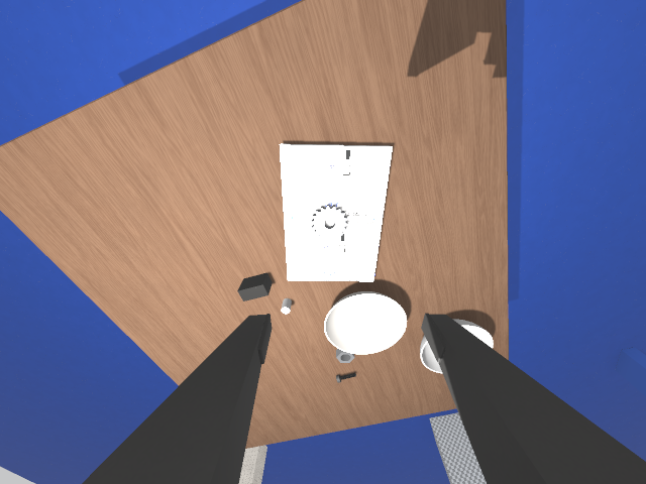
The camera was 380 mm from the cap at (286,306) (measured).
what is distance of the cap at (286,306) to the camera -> 380 mm
